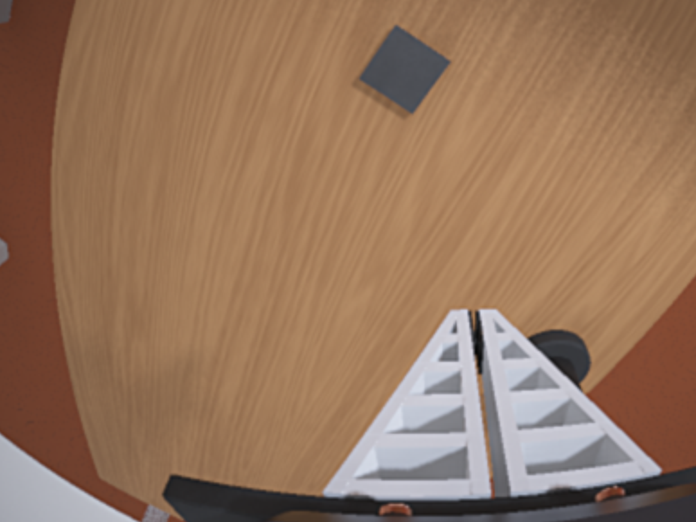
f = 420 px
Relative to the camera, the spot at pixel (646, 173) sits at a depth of 292 mm.
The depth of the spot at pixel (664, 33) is 230 mm.
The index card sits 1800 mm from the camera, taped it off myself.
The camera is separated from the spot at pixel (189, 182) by 383 mm.
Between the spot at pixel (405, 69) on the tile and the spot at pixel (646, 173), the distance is 224 mm.
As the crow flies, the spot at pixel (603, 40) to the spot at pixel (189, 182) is 380 mm.
